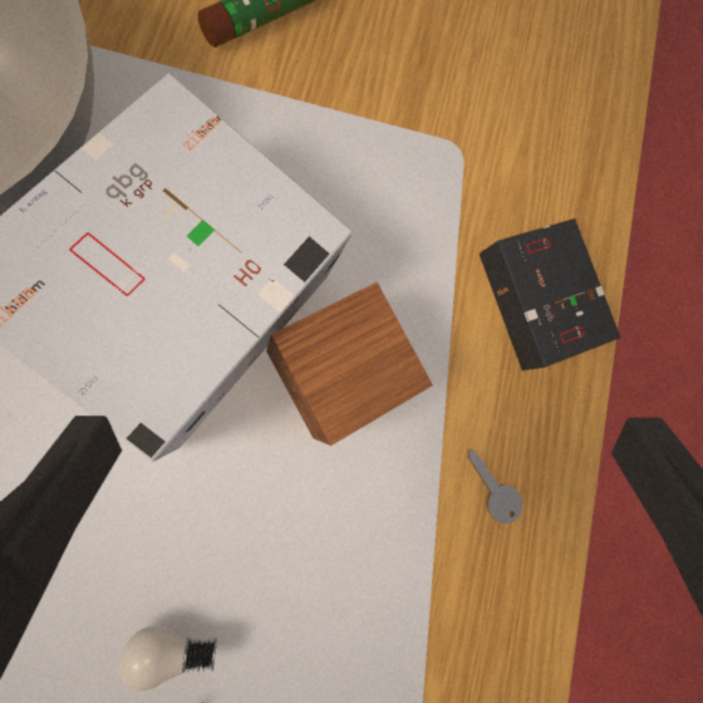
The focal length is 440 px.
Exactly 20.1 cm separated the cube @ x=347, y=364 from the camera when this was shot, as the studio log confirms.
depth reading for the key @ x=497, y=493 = 26.8 cm
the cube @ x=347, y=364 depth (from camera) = 20.1 cm
